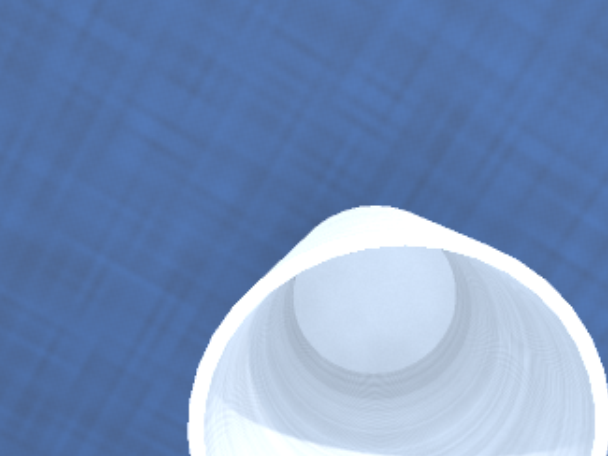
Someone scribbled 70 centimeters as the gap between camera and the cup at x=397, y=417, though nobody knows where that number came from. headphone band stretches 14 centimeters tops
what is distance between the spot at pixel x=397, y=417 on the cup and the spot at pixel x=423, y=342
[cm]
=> 3.2
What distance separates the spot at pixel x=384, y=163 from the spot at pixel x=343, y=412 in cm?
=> 7.7
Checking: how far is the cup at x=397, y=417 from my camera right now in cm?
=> 22.2
